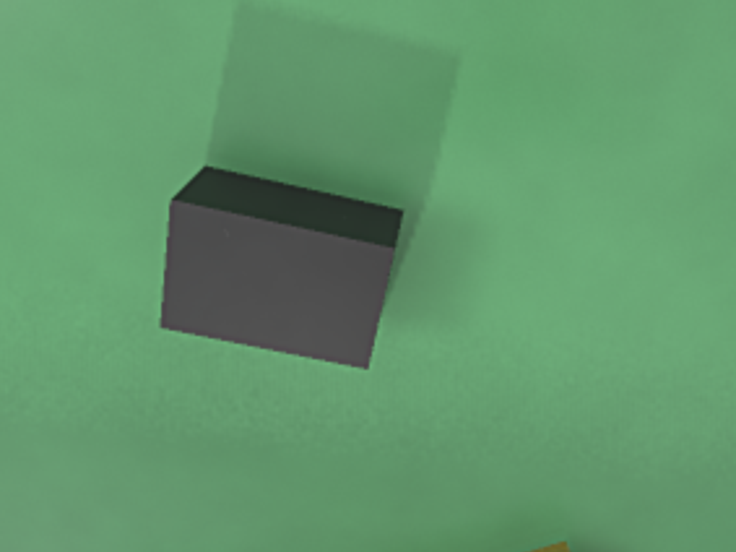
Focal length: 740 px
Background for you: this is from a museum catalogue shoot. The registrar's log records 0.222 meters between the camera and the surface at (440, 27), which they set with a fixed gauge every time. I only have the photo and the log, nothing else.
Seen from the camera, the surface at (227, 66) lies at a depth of 0.238 meters.
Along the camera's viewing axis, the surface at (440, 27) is 0.222 meters out.
